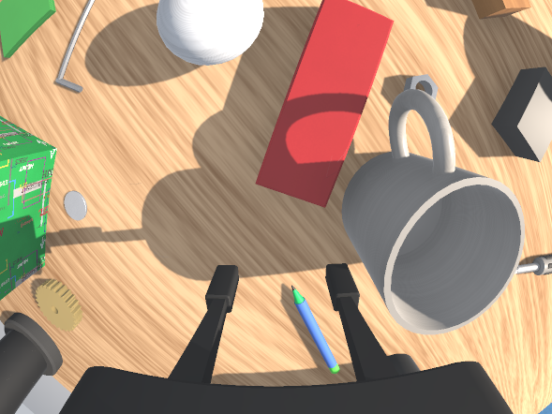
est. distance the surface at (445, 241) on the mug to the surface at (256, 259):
0.13 metres
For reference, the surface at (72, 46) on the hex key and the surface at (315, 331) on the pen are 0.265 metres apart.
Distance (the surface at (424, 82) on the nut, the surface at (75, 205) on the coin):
0.247 metres
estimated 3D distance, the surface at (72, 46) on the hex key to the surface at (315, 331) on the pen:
0.265 metres
